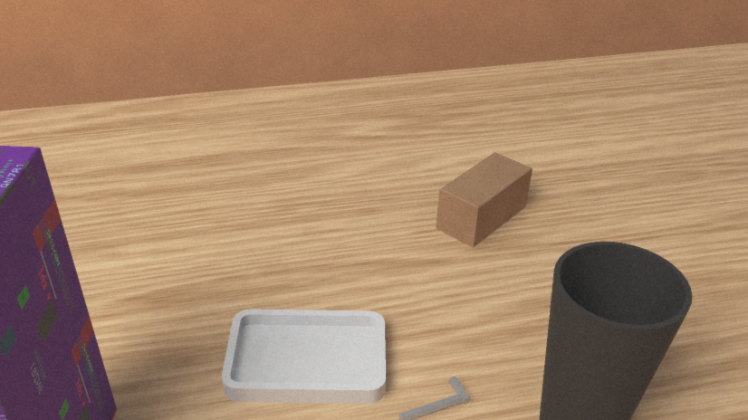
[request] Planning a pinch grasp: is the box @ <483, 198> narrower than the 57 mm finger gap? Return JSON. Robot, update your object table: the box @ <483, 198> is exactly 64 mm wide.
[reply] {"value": false}
